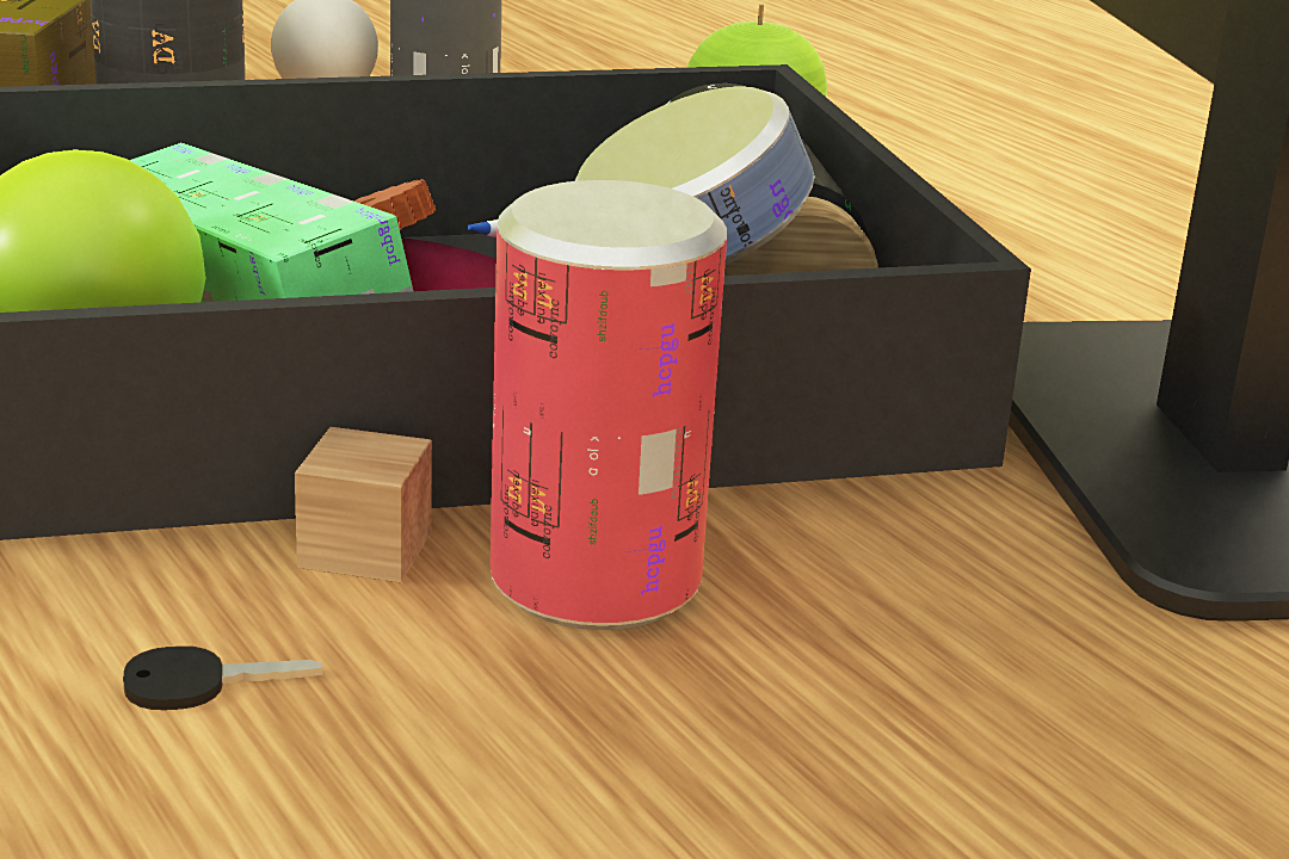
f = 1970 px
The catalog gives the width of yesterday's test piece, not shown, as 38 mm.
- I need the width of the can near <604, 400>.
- About 64 mm.
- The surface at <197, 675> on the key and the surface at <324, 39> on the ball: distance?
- About 563 mm.
